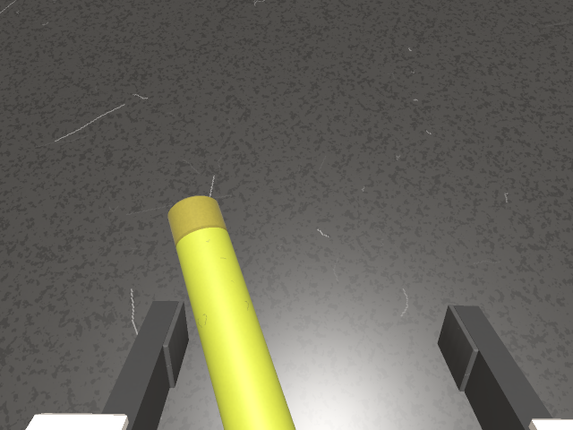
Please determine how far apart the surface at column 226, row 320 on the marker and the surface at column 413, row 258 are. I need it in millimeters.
67
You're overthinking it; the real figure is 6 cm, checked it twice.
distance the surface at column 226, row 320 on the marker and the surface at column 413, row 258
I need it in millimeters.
60
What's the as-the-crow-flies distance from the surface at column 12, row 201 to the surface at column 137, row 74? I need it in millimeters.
68
